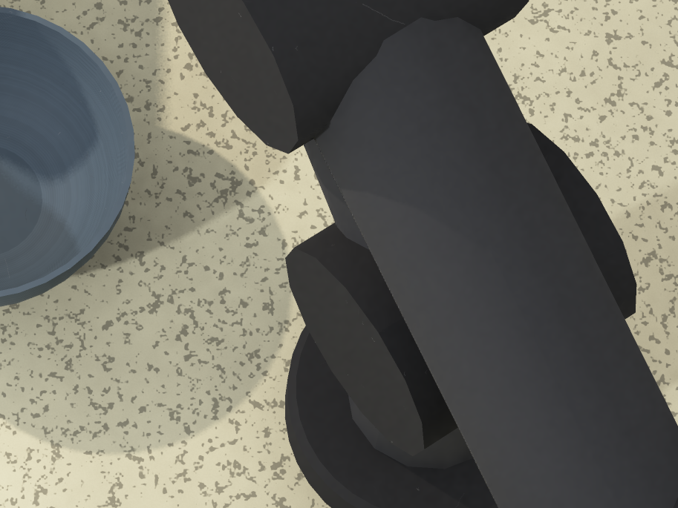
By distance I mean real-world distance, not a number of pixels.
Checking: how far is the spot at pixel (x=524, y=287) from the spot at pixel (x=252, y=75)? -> 13.7 cm
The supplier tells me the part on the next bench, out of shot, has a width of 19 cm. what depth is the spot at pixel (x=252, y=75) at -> 107.9 cm
